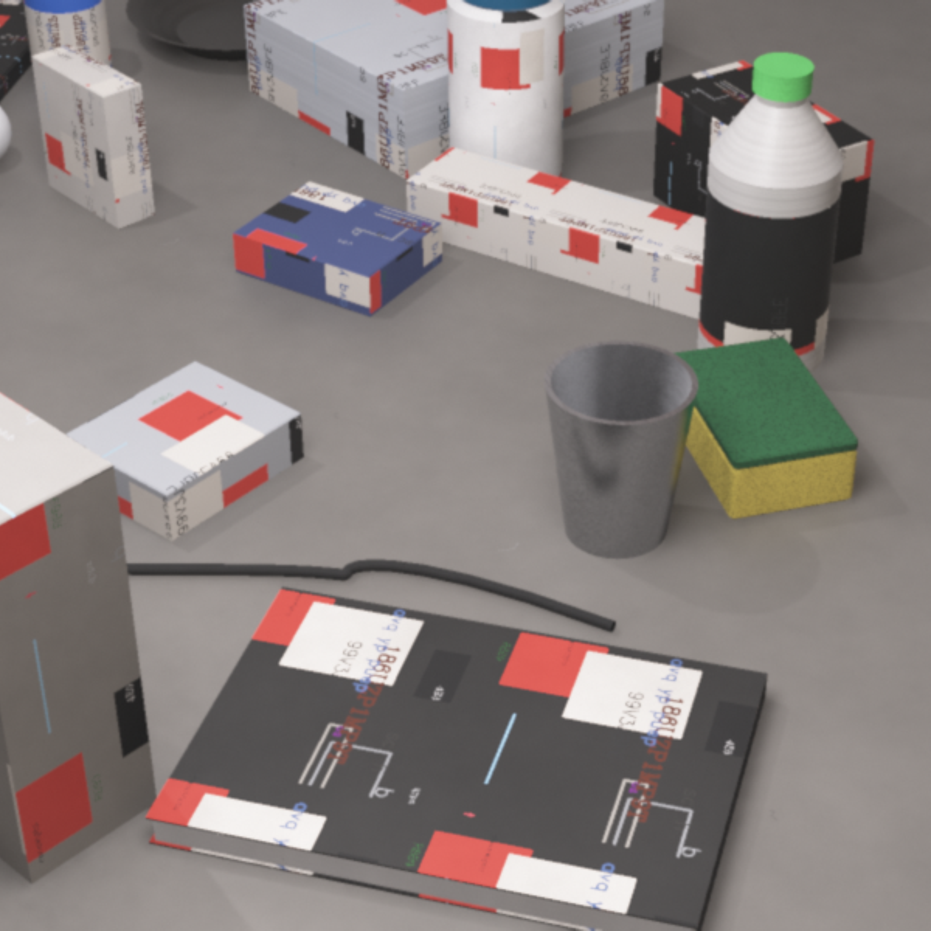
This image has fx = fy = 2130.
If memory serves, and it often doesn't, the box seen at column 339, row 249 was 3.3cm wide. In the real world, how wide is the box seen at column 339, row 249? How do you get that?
Distance: about 121.0 cm
Endpoints: (250, 221), (422, 274)
Span in the image = sqrt((422 - 250)^2 + (274 - 221)^2) = 180 px
Actual span = distance * span in the image / focal length = 121.0 * 180 / 2130 = 10.2 cm
